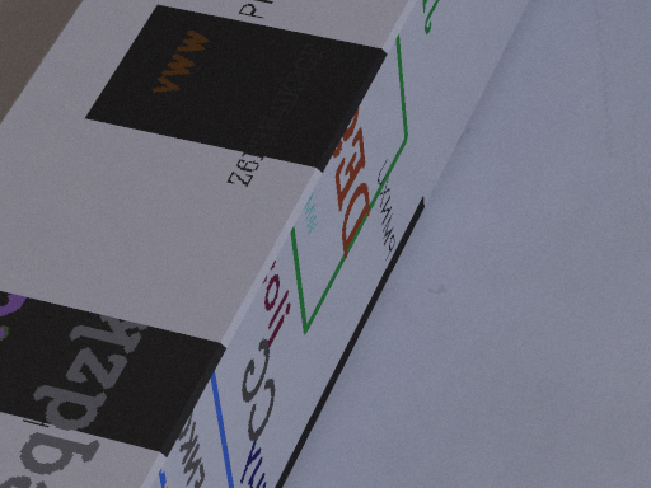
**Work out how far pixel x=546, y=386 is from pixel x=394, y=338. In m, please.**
0.024 m

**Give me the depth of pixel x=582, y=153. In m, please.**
0.435 m

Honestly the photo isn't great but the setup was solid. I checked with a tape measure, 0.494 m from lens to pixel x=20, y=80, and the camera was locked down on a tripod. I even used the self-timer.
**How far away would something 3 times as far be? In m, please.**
1.482 m

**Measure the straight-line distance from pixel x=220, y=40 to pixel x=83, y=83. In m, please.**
0.022 m

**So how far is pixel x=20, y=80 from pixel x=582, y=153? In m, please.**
0.099 m

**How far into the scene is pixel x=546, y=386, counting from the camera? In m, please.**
0.434 m

